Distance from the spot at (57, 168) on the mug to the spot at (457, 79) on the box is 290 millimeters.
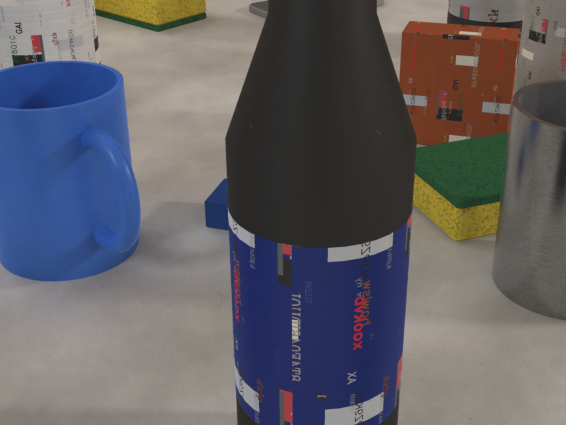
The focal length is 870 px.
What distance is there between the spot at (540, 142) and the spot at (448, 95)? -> 206 millimeters
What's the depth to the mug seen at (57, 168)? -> 435 millimeters from the camera.
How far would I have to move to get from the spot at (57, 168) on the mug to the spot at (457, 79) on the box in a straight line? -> Straight line: 290 millimeters.
